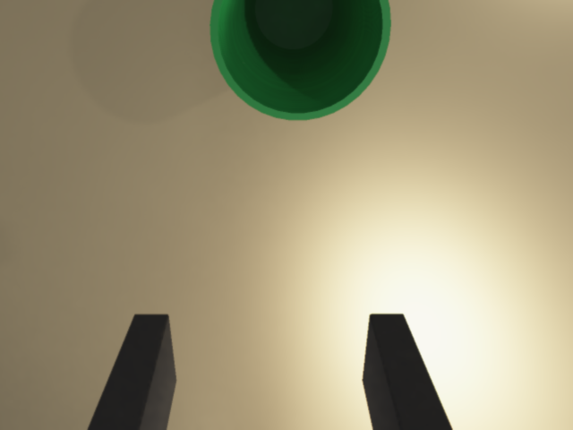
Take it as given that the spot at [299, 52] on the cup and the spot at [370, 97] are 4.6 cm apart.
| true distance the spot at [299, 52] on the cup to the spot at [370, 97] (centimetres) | 4.6 |
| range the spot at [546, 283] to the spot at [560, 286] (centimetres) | 0.9 |
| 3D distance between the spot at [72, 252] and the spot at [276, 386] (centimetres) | 16.5 |
